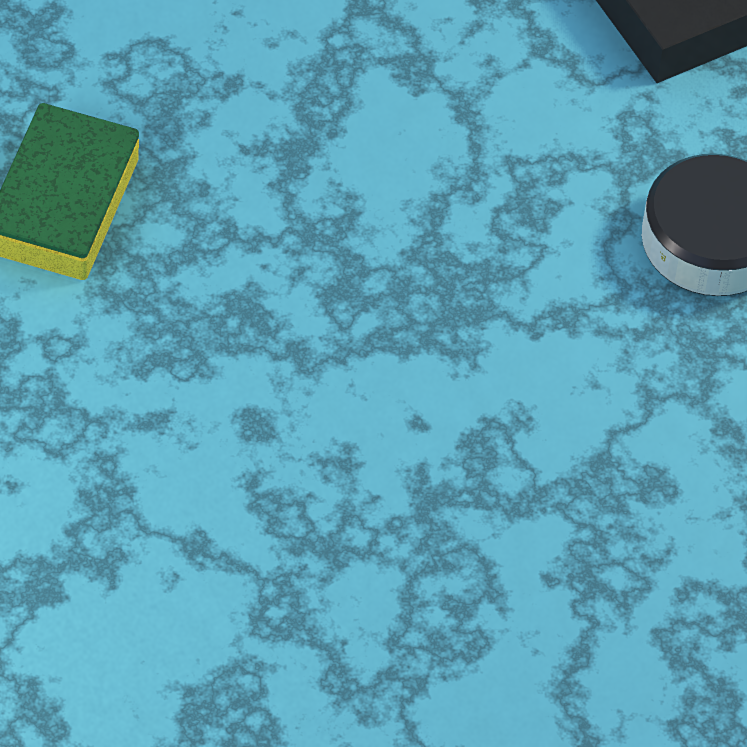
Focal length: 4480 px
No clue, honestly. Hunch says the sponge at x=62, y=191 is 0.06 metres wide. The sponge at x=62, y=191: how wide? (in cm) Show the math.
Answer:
Distance from the camera ≈ 265.2 cm
Edge pixels: (10, 168), (114, 213)
Apparent size = sqrt((114 - 10)^2 + (213 - 168)^2) = 113 px
True size = distance from the camera * apparent size / focal length = 265.2 * 113 / 4480 = 6.7 cm
